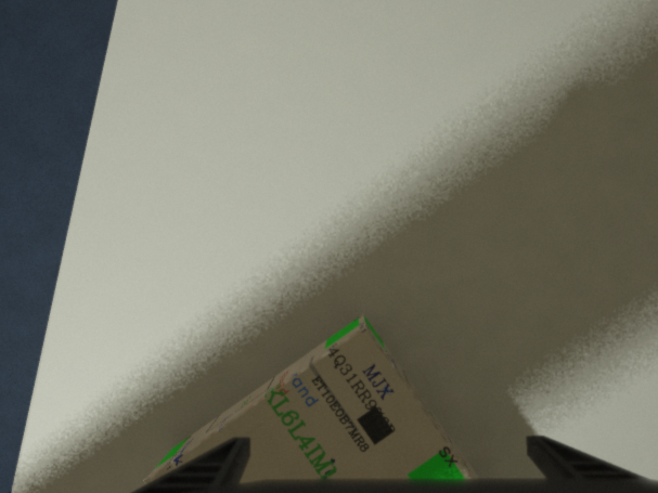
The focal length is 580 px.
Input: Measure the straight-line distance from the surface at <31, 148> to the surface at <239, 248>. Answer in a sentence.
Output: Taking depth into account, the surface at <31, 148> and the surface at <239, 248> are 1.124 meters apart.
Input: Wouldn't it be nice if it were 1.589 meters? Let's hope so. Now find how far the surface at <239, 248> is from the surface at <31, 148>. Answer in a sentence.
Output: The direct distance between the surface at <31, 148> and the surface at <239, 248> works out to 1.124 meters.
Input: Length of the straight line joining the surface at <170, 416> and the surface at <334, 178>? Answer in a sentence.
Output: A string stretched from the surface at <170, 416> to the surface at <334, 178> would measure 0.134 meters.
